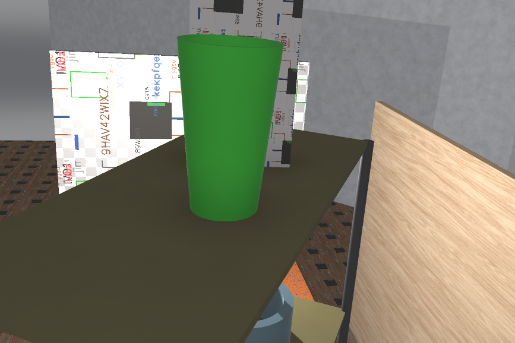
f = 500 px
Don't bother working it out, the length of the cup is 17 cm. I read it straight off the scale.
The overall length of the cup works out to 17 cm.
